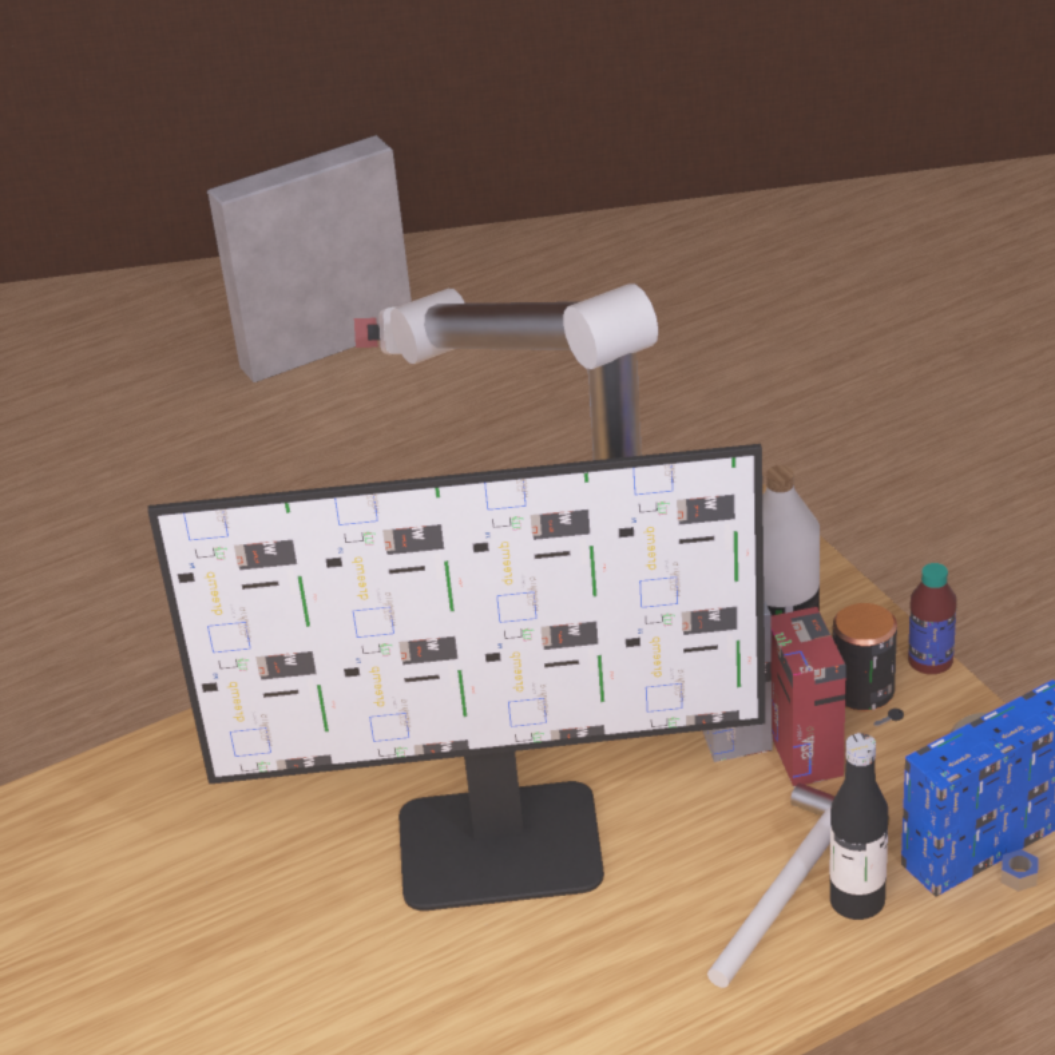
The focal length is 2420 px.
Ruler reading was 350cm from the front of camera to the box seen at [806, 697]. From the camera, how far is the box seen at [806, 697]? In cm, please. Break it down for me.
Distance from the camera ≈ 350.0 cm (your figure)
No estimate is needed, so the answer is 350.0 cm.
